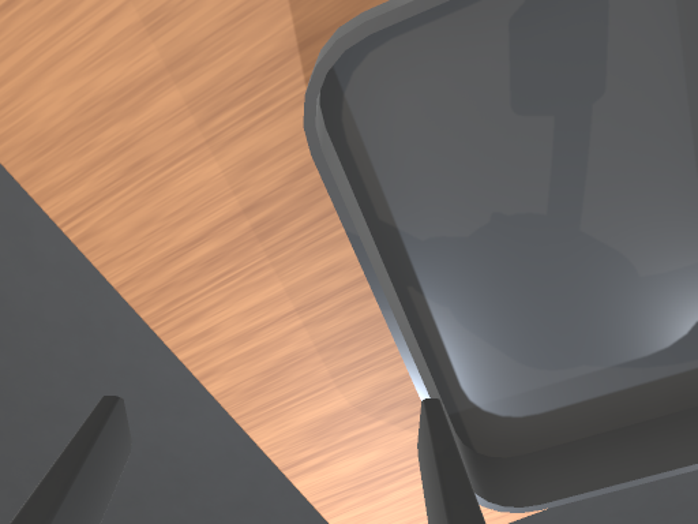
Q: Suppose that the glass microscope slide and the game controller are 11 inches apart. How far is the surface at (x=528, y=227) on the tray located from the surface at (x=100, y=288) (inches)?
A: 38 inches
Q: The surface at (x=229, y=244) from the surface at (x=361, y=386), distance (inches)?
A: 5.1 inches
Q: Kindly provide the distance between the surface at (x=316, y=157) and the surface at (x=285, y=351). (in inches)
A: 5.9 inches
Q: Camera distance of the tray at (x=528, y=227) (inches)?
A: 12.5 inches
